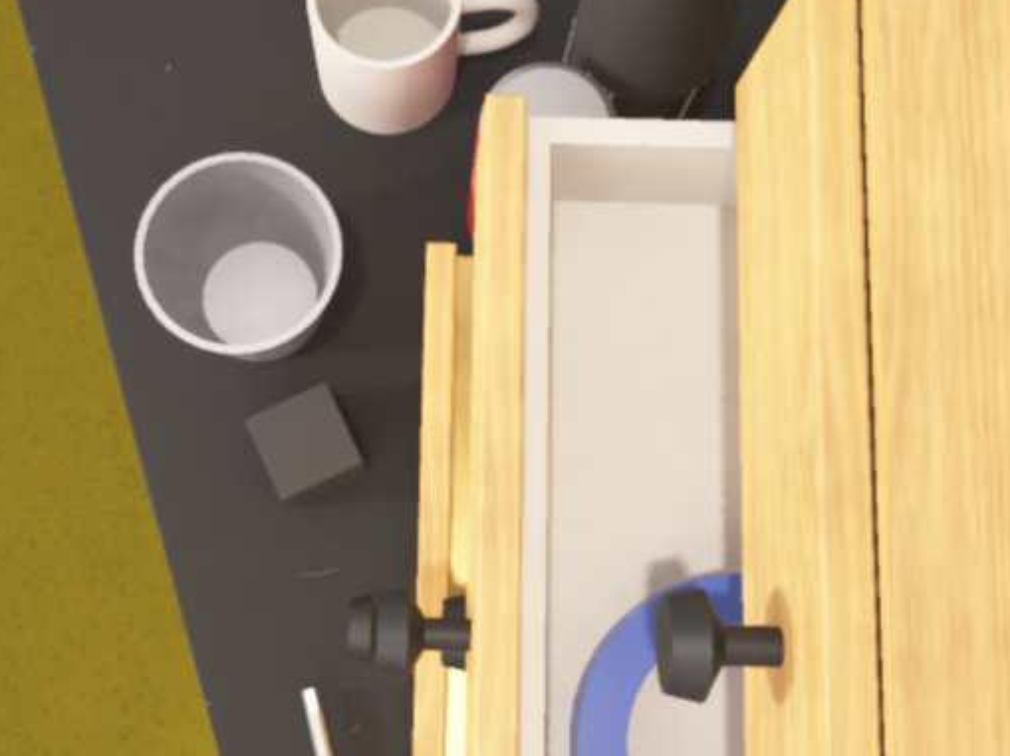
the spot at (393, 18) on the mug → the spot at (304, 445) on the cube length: 21.8 centimeters
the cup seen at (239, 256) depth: 66.7 centimeters
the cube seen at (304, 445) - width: 3.8 centimeters
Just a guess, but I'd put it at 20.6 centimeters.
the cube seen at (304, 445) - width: 3.8 centimeters
